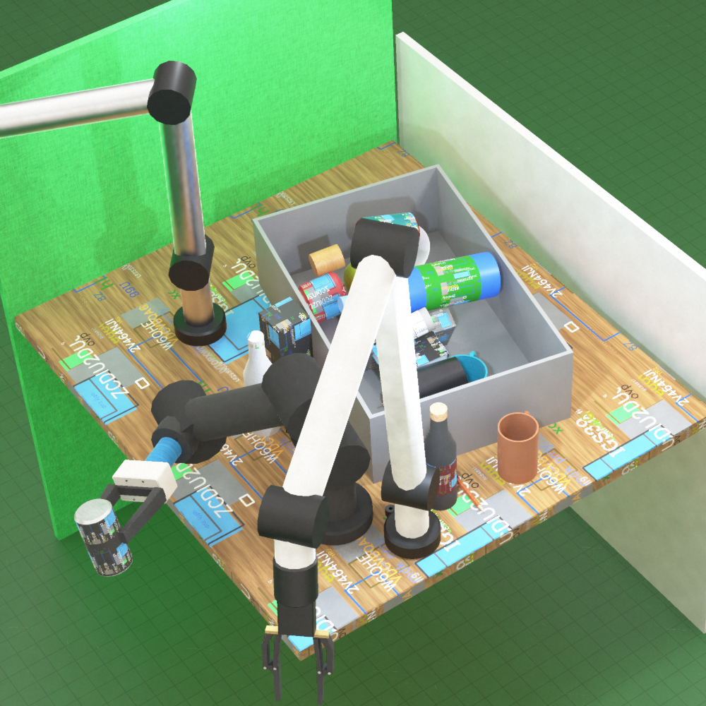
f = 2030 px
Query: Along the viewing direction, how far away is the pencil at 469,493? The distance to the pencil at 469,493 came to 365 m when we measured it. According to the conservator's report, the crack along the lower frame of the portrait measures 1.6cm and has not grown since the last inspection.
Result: It looks closer to 365cm, so I'd double-check that 365 m.
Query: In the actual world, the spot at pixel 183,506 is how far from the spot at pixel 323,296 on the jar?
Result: That's roughly 53cm.
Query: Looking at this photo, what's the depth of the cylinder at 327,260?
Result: Close to 395cm.
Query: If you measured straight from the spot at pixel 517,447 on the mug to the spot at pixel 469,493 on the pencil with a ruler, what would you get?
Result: 13cm
